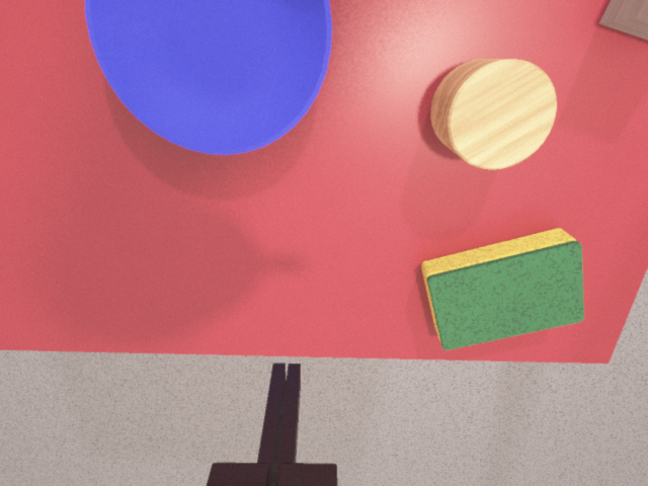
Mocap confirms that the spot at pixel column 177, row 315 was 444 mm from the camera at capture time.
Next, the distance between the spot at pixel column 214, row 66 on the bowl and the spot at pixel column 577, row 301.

~397 mm.

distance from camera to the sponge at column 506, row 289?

~375 mm.

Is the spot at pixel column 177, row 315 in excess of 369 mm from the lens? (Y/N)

Y.

